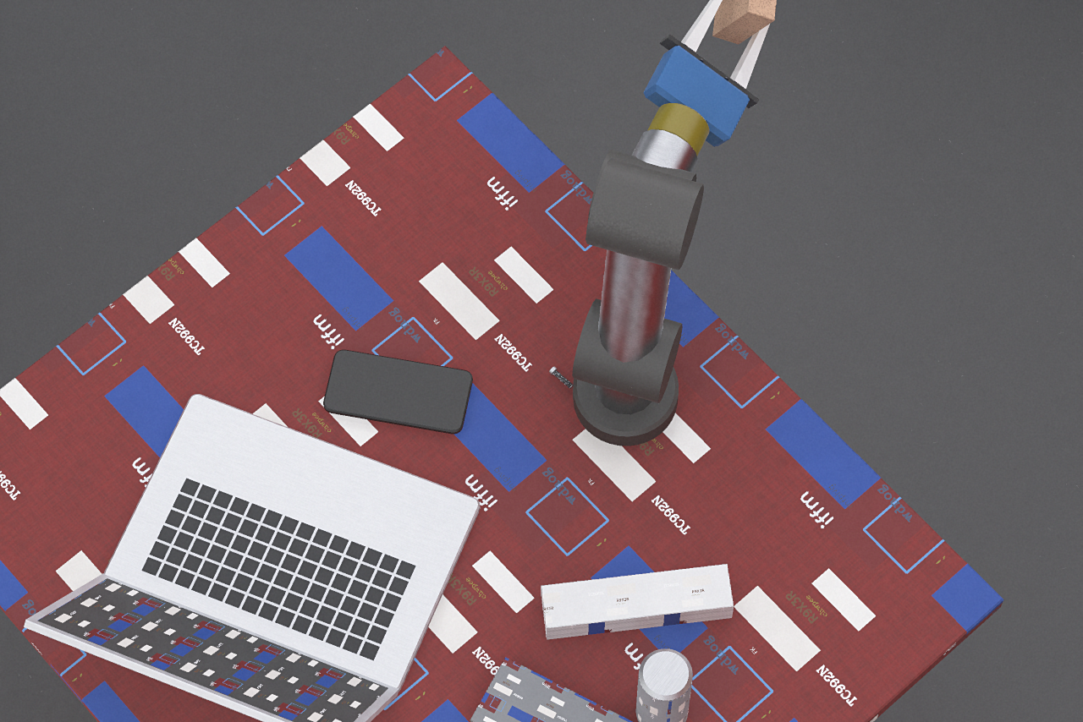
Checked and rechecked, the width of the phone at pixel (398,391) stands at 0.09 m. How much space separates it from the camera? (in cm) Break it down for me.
Physical size: about 9.0 cm (your figure)
Endpoints: (392, 423), (403, 359)
Apparent size = sqrt((403 - 392)^2 + (423 - 359)^2) = 65 px
Focal length: about 2880 px
Depth = focal length * physical size / apparent size = 2880 * 9.0 / 65 = 398.8 cm
